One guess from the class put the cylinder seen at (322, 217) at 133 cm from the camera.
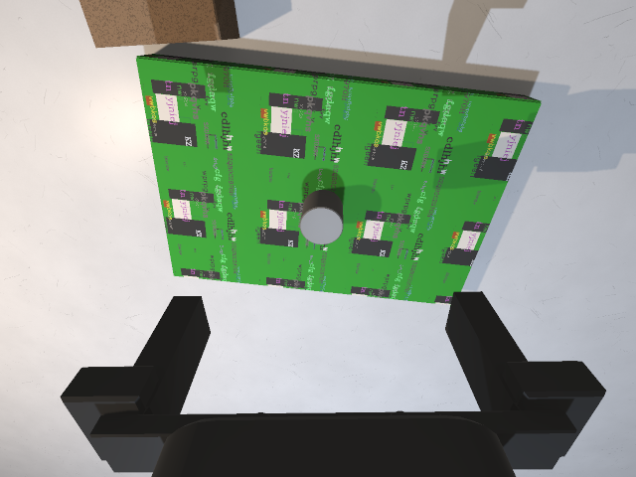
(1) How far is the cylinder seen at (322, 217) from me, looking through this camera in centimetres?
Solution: 21
